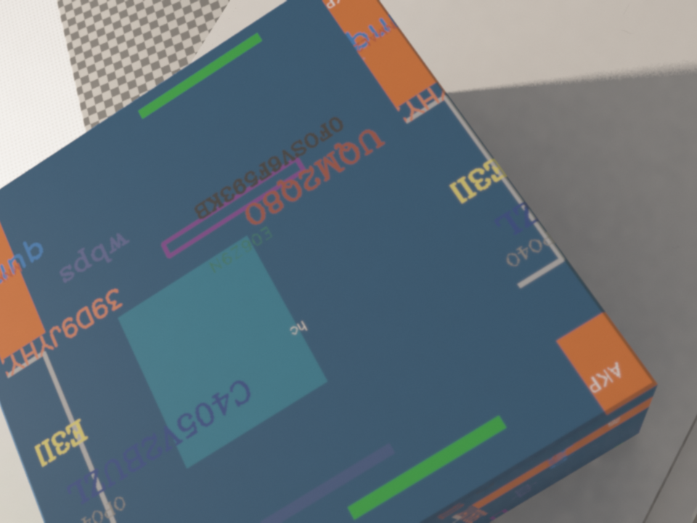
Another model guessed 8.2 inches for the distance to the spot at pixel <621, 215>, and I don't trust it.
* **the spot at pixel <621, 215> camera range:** 11 inches
